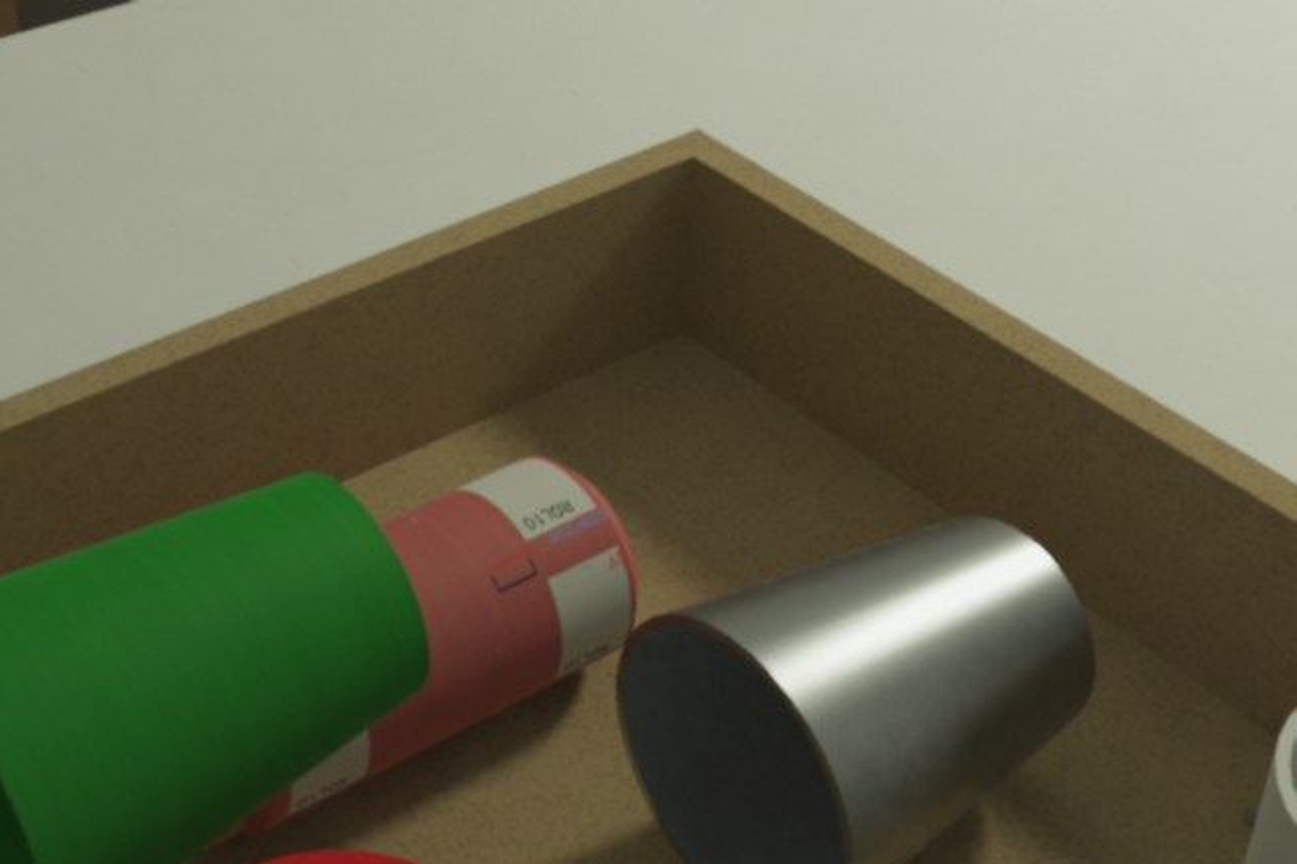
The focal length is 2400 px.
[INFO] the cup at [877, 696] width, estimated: 0.078 m.
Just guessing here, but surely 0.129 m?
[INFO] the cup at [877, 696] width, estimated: 0.078 m.
